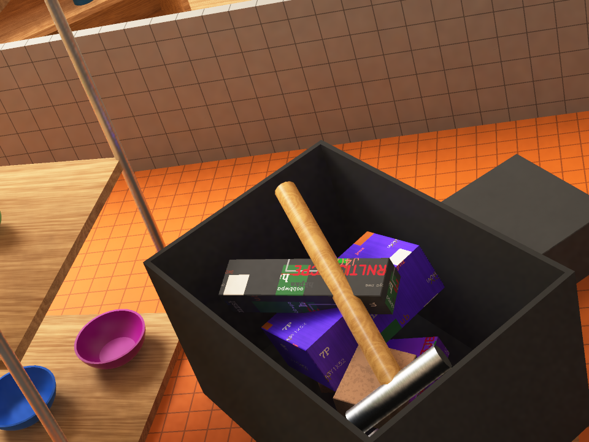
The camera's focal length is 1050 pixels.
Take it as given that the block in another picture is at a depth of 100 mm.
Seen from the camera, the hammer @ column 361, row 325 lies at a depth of 1040 mm.
